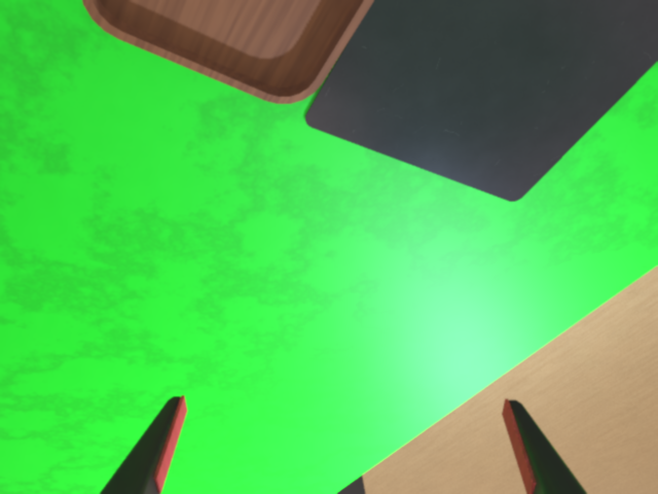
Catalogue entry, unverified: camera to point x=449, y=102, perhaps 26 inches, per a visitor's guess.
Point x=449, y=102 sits 15 inches from the camera.
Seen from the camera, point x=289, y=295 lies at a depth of 20 inches.
